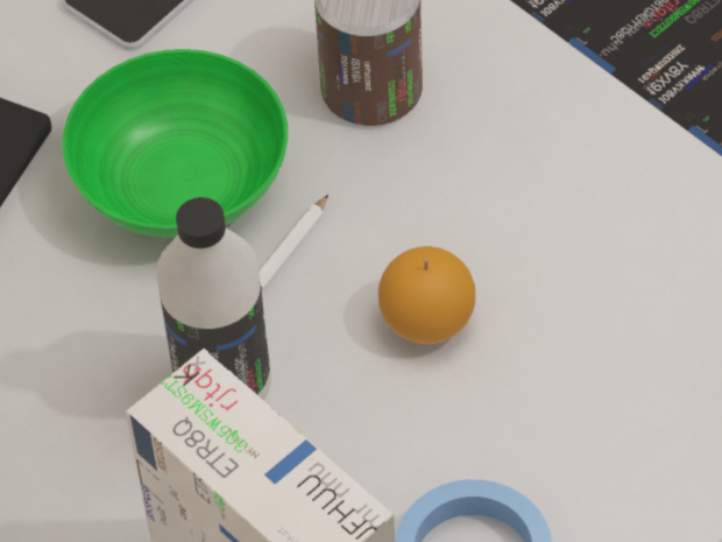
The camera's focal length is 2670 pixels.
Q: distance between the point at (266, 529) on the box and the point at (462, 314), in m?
~0.32 m.
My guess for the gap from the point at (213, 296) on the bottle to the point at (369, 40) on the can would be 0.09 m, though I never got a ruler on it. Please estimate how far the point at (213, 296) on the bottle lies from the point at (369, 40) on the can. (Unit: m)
~0.26 m.
